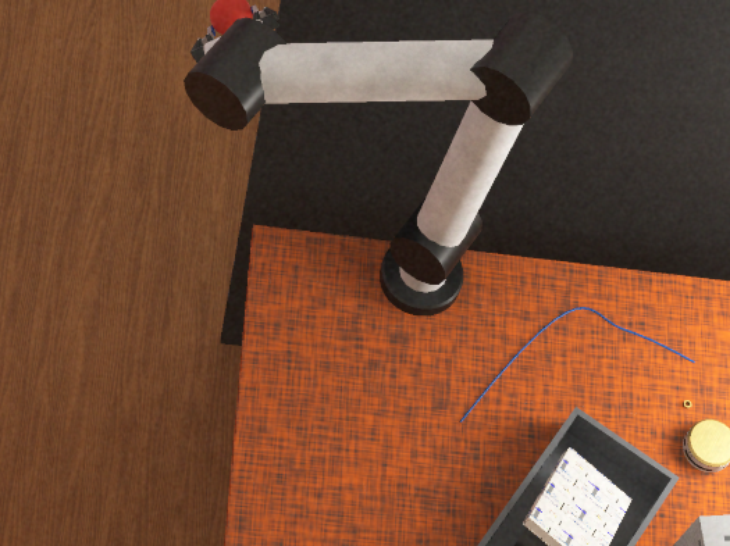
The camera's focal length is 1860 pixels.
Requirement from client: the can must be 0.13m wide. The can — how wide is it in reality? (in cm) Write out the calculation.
Distance from the camera ≈ 304.2 cm
Edges: (691, 427), (727, 463)
Apparent size = √((727 - 691)² + (463 - 427)²) = 51 px
Physical size = distance from the camera × apparent size / focal length = 304.2 × 51 / 1860 = 8.3 cm
